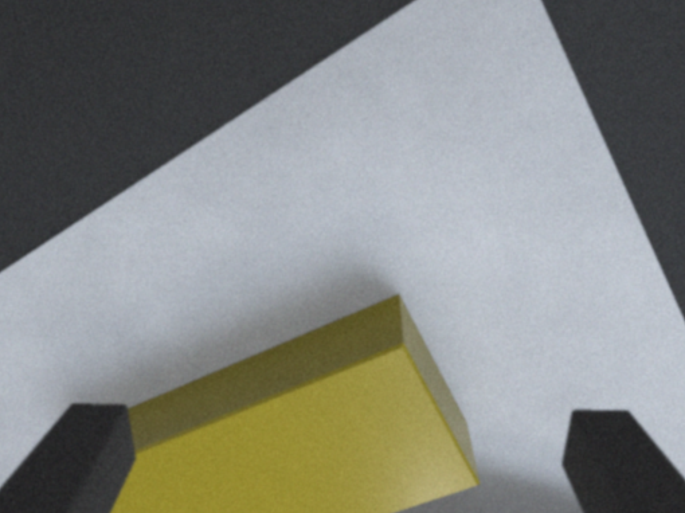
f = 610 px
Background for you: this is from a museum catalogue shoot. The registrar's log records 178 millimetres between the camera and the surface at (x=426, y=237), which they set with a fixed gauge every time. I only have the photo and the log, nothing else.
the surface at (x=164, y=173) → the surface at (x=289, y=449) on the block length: 87 millimetres
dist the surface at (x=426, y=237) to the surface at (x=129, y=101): 91 millimetres
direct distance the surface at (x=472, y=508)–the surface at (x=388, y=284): 97 millimetres
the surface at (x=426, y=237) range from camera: 178 millimetres
